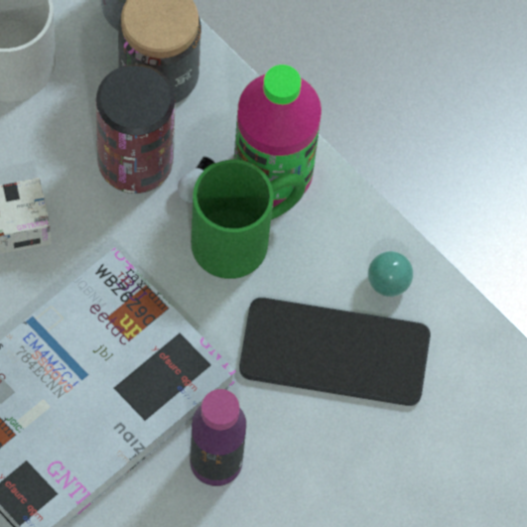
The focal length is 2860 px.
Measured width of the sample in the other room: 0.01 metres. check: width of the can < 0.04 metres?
No

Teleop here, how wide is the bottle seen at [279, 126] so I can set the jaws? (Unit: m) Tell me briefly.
Just about 0.07 metres.

